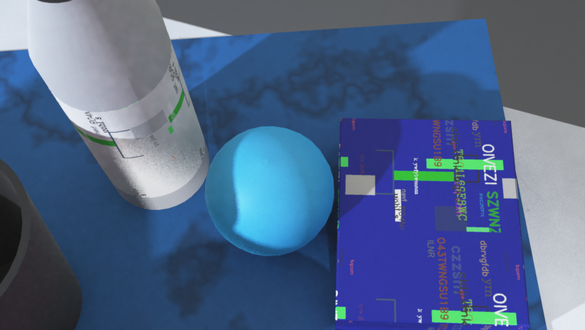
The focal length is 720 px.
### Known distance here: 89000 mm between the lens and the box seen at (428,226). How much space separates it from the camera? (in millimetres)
89000 mm can't be right. It looks like about 310 mm.

